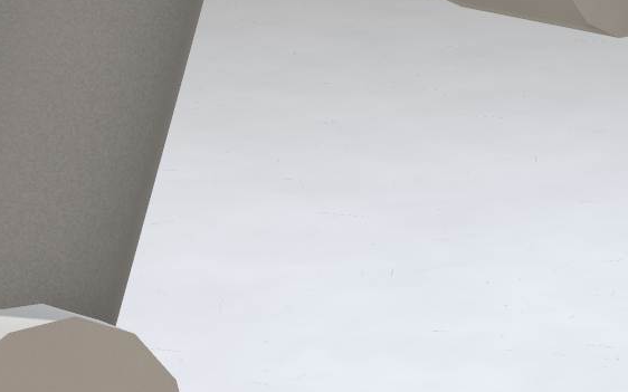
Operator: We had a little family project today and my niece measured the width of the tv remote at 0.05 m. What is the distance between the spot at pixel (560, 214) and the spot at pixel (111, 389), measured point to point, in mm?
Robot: about 861 mm
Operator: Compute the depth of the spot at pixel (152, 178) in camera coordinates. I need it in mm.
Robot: about 582 mm
